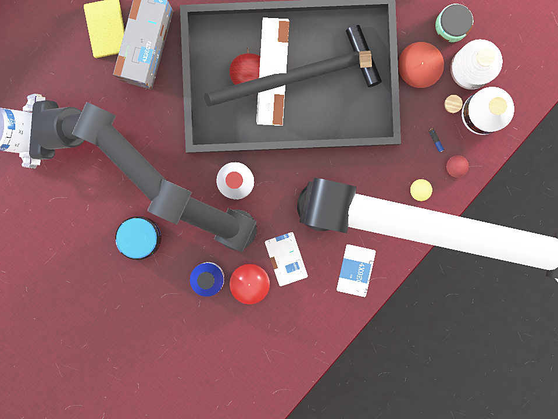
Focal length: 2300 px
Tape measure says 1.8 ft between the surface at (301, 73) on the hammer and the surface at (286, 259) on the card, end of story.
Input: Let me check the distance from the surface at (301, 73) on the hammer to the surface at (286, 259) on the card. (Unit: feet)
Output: 1.8 ft
